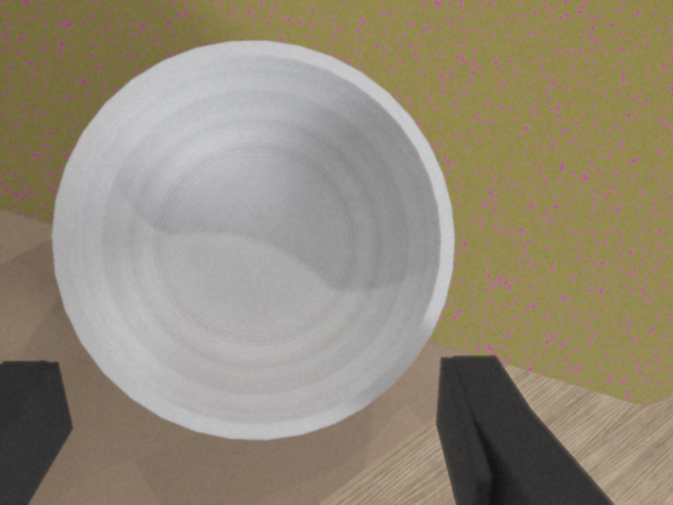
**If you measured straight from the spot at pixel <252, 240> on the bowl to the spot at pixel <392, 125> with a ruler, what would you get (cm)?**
I'd say 4.3 centimetres.

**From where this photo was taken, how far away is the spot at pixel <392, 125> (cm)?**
13.1 centimetres.

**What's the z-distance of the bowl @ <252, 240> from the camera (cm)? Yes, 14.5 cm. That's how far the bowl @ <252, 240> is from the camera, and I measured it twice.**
The depth is 14.5 centimetres.

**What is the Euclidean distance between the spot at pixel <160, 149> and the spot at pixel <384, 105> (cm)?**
It comes to 5 centimetres.

